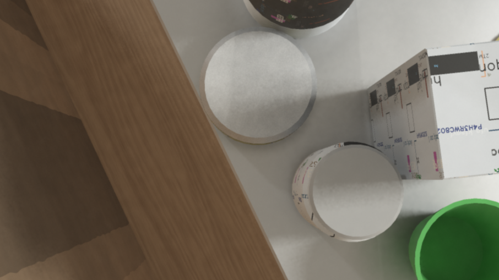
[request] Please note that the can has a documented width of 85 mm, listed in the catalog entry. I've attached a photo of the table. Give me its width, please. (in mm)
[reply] 85 mm
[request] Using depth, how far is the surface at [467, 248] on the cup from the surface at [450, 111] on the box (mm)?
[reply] 226 mm
